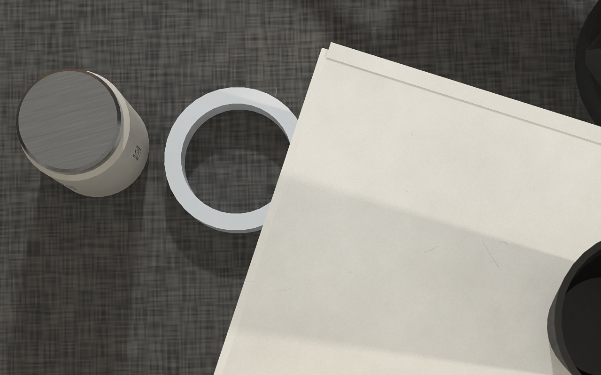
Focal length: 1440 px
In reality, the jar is 7 cm wide.
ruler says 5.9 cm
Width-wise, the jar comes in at 5.9 cm.
